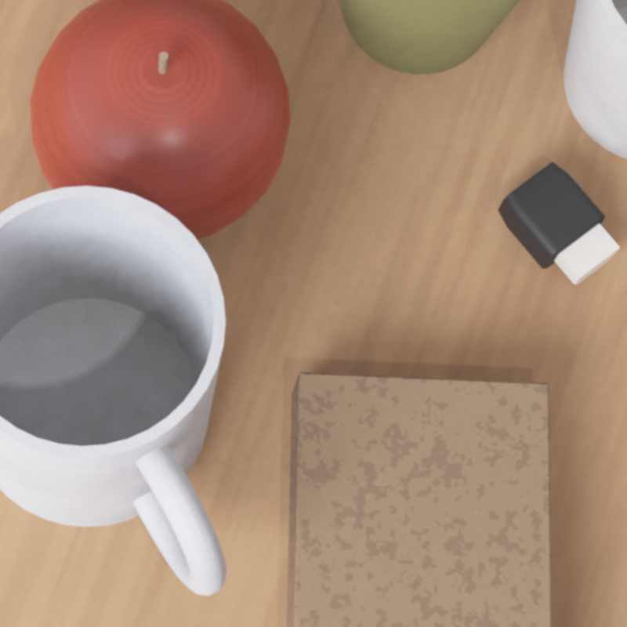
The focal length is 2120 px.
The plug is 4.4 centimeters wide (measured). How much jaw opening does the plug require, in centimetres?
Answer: 4.4 centimeters
